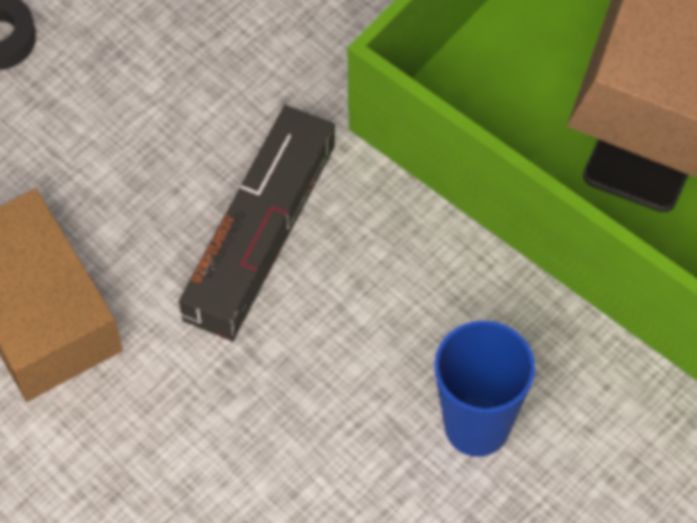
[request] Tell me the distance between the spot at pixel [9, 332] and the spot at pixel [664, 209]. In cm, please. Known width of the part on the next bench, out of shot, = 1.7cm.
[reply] roughly 51cm
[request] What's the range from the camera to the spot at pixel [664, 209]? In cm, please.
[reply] Maybe 161cm.
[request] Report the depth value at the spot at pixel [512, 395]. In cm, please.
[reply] Approximately 151cm.
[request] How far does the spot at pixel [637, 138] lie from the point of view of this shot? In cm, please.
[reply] 152cm from the camera.
